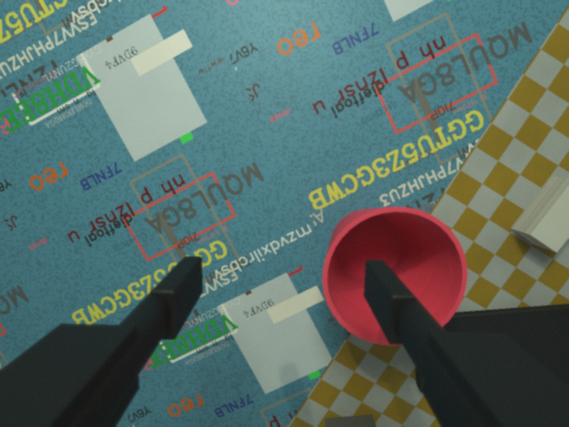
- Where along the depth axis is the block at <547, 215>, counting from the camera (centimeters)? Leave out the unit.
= 27.7
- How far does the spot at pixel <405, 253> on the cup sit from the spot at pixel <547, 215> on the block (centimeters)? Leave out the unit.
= 10.5
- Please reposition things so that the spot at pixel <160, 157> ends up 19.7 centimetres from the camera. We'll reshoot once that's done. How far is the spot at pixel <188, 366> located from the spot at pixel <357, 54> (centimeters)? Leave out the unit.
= 29.8
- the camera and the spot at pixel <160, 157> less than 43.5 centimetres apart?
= yes
